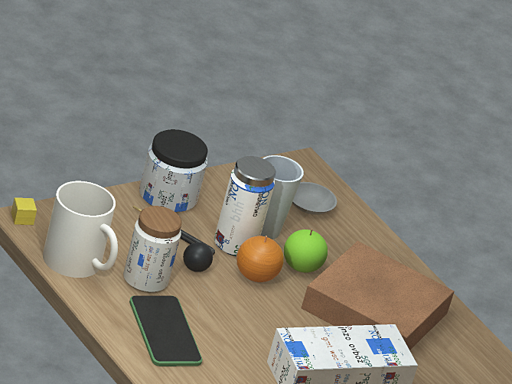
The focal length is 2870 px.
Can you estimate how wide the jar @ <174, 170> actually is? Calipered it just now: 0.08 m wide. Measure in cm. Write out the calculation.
Physical span = 8.0 cm (your figure)
There's nothing to calculate: the width is 8.0 cm.
